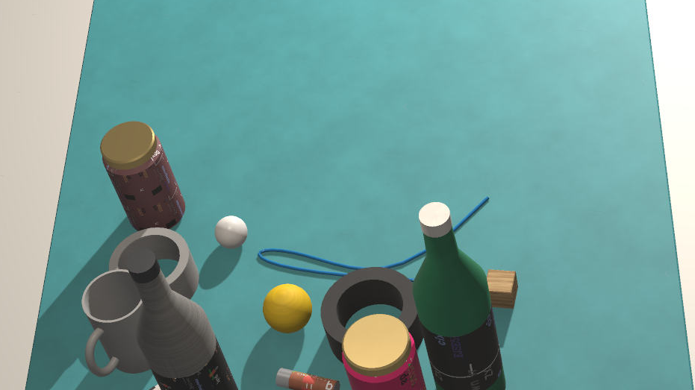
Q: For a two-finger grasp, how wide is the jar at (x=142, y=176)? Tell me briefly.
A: Close to 0.07 metres.
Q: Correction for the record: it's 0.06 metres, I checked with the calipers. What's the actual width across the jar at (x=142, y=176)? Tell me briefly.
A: 0.06 metres
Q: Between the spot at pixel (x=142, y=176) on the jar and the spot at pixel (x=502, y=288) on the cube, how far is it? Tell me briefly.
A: 0.38 metres
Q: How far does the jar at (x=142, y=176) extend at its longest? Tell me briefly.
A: It's 0.12 metres long.
